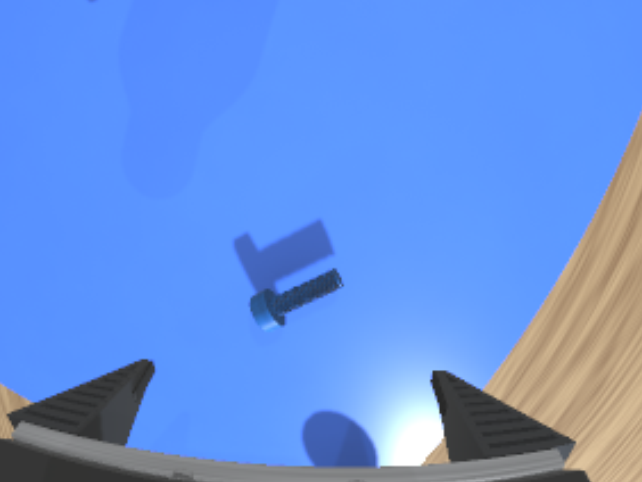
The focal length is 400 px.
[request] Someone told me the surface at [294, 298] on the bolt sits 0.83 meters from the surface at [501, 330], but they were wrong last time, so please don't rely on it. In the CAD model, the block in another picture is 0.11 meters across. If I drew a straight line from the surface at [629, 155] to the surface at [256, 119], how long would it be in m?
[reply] 0.19 meters
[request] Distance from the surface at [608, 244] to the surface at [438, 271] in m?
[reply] 0.1 meters
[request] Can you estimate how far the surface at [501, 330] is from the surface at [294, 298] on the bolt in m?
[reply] 0.11 meters
